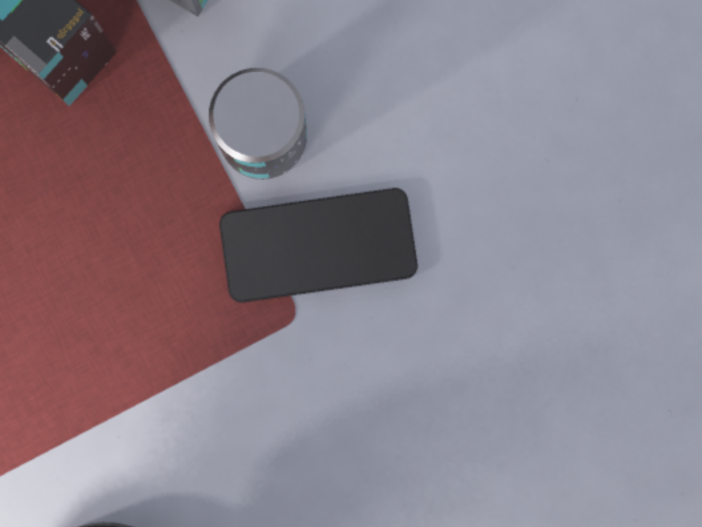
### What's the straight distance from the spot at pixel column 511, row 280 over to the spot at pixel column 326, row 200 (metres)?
about 0.17 meters

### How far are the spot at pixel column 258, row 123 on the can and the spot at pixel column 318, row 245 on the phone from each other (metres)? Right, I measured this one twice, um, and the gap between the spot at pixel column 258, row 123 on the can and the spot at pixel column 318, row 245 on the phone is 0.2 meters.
0.2 meters

